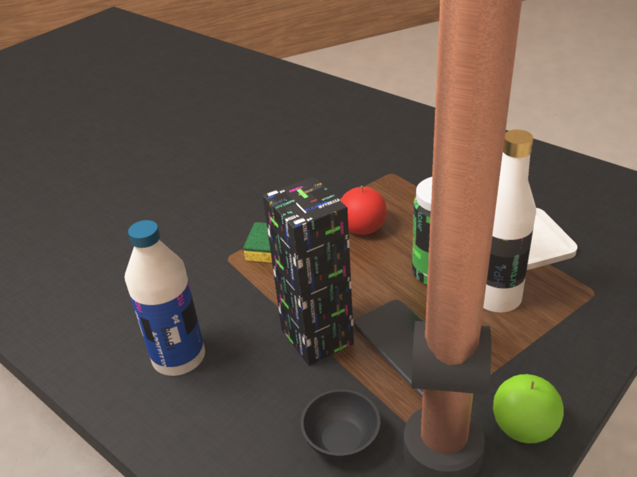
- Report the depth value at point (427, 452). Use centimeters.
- 66.6 centimeters
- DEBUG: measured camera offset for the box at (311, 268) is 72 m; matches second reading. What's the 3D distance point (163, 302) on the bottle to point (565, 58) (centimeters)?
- 275.3 centimeters
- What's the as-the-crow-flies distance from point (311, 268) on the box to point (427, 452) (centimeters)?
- 21.5 centimeters
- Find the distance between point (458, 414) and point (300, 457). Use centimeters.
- 18.1 centimeters
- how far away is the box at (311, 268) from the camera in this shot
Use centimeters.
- 72 m can't be right. It looks like about 72 centimeters.
